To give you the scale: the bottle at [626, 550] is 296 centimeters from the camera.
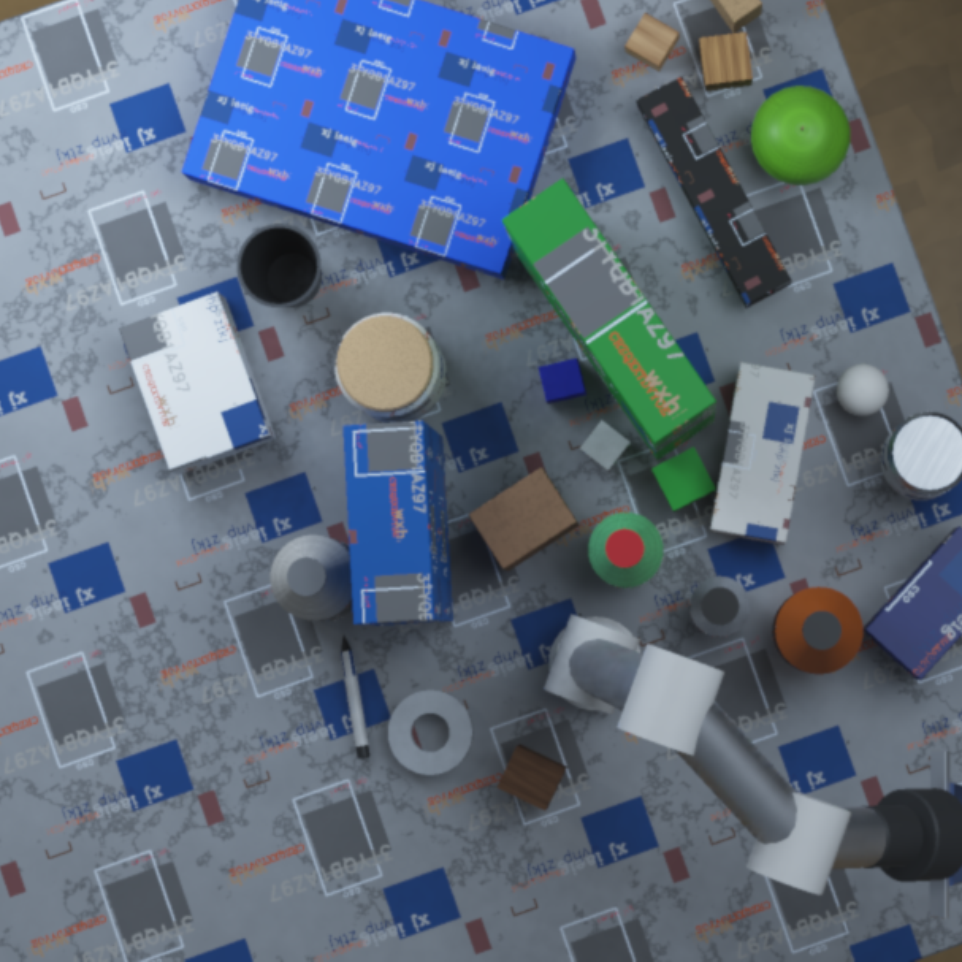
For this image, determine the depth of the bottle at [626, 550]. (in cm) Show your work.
Depth ~ 296.0 cm (from the question)
There's nothing to calculate: the depth is 296.0 cm.
